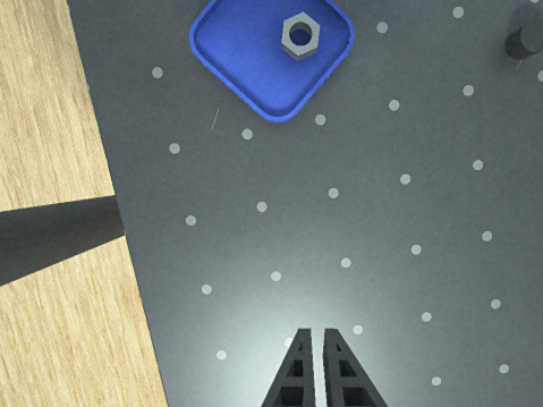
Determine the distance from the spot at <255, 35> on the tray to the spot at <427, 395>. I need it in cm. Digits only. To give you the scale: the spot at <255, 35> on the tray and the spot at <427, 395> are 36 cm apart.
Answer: 36
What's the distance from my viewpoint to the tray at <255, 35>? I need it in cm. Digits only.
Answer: 32.1
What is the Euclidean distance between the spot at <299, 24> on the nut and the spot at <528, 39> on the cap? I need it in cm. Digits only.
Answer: 18.1
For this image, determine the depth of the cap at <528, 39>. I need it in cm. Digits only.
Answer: 29.5
